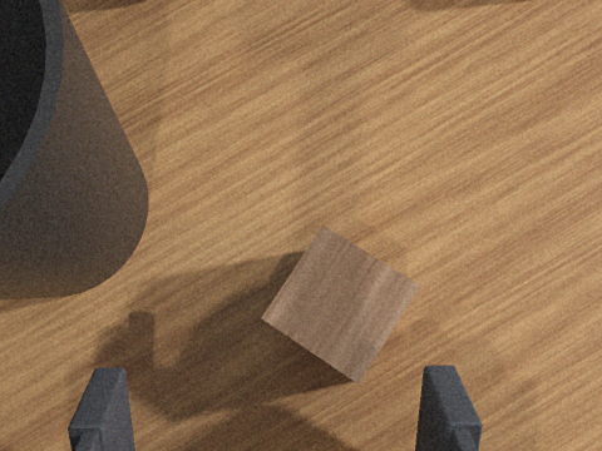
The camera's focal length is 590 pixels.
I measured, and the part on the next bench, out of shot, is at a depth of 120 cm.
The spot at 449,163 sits 17.8 cm from the camera.
